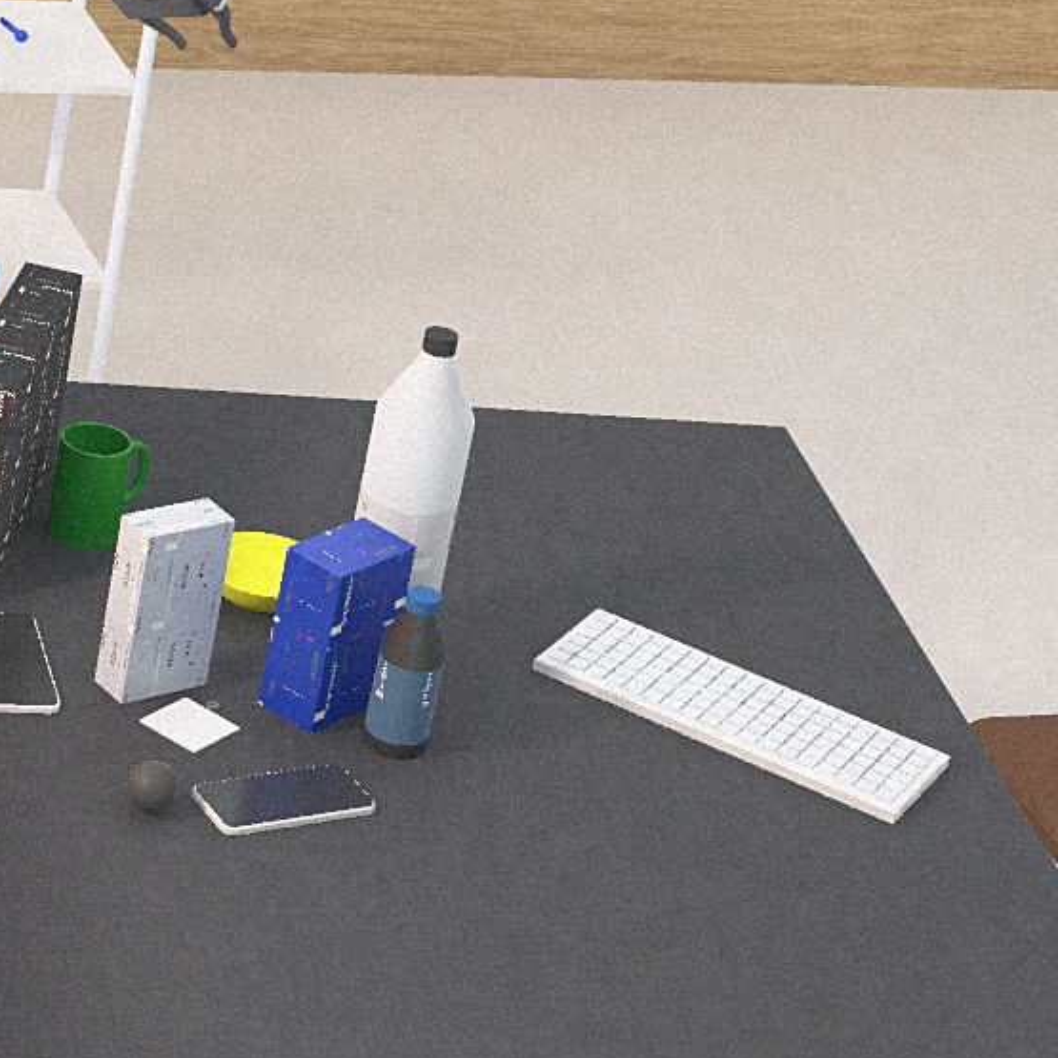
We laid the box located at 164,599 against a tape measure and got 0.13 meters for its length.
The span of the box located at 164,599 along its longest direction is 0.13 meters.
